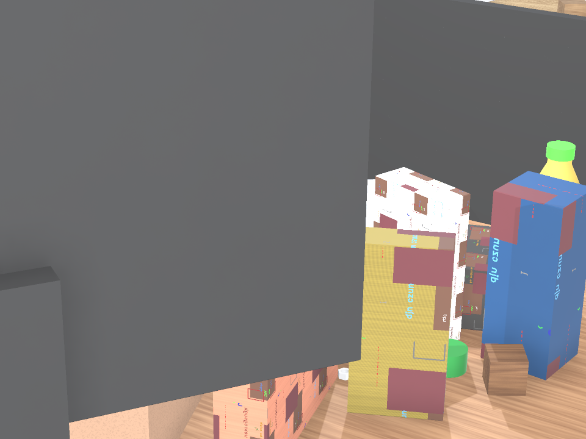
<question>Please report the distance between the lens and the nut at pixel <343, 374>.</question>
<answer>around 52.9 inches</answer>
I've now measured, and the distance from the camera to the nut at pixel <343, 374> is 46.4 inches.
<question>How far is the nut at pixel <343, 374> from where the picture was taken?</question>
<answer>46.4 inches</answer>
